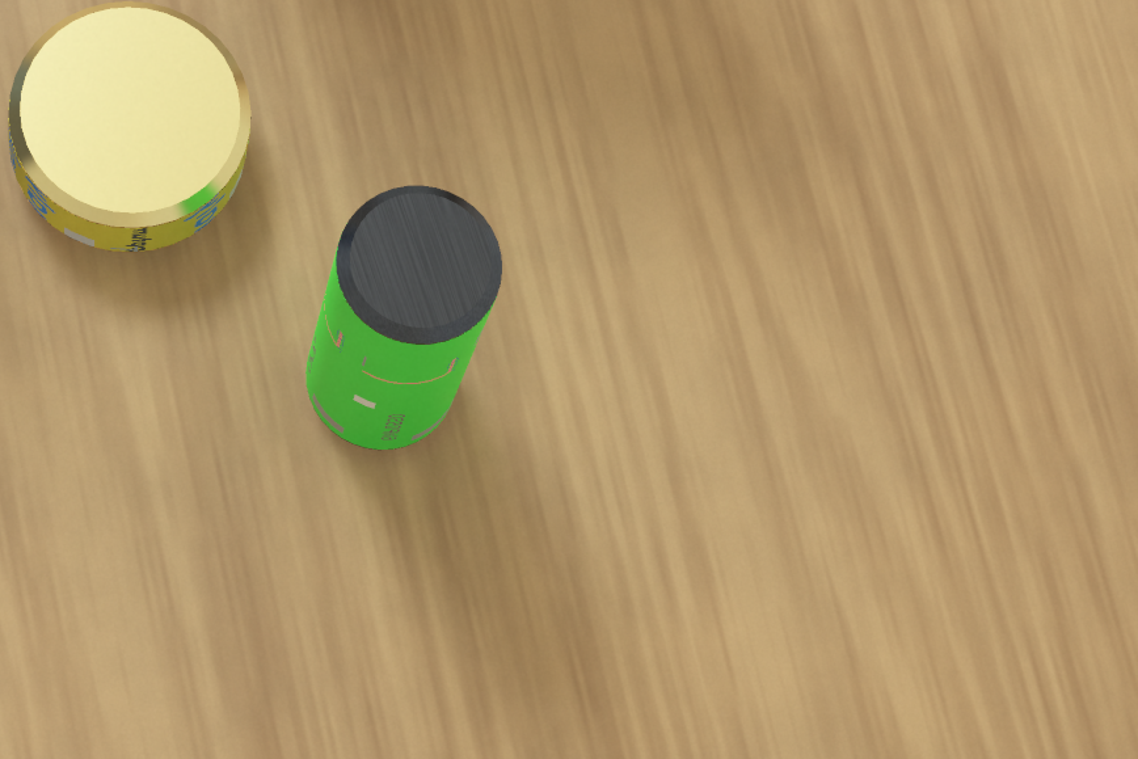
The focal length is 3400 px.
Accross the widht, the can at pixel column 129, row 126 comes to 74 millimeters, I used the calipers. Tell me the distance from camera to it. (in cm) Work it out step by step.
Actual size = 7.4 cm (given)
Edge pixels: (8, 118), (248, 135)
Size in pixels = sqrt((248 - 8)^2 + (135 - 118)^2) = 241 px
Depth = focal length * actual size / size in pixels = 3400 * 7.4 / 241 = 104.4 cm
